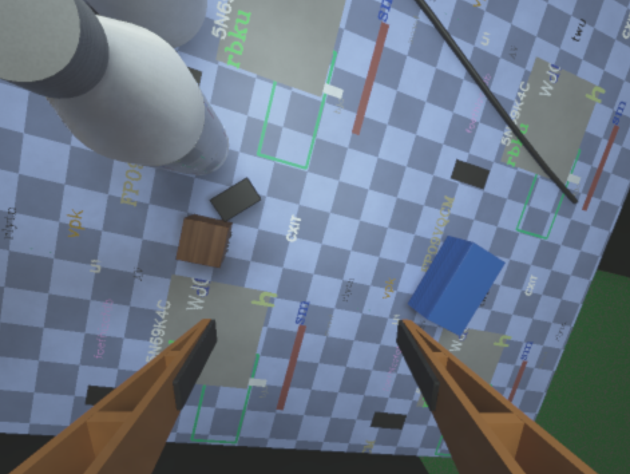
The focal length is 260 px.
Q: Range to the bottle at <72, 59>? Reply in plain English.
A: About 6.5 cm from the camera.
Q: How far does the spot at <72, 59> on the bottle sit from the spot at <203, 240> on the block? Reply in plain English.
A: Straight line: 17 cm.
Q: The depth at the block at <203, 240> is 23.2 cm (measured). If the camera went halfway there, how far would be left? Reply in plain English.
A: It works out to 11.6 cm.
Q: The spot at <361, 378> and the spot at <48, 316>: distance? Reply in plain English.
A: 34.4 cm
